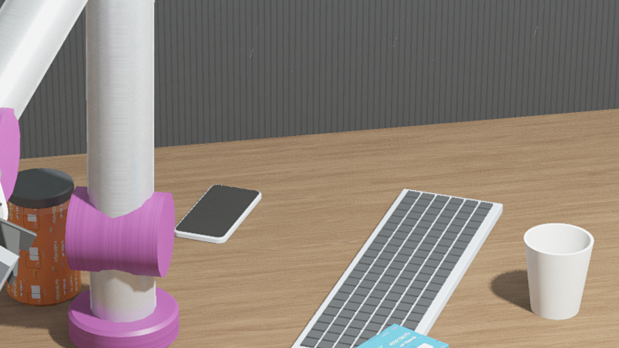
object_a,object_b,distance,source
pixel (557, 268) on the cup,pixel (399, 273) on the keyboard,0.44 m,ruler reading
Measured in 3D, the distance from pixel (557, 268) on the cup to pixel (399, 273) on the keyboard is 0.44 m.
